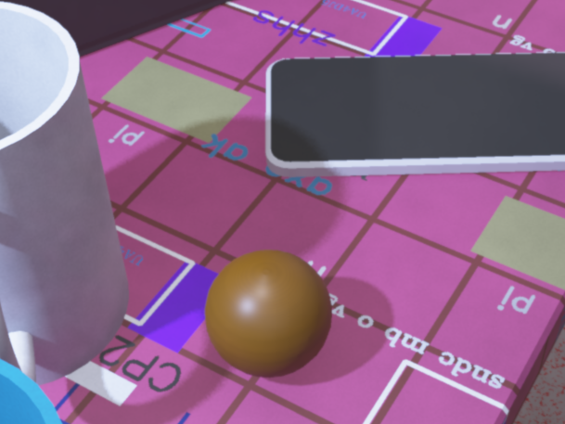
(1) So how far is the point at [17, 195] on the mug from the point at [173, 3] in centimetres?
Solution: 21.1
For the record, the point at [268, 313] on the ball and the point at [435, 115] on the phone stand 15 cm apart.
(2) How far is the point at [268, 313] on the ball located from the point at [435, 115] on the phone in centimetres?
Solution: 15
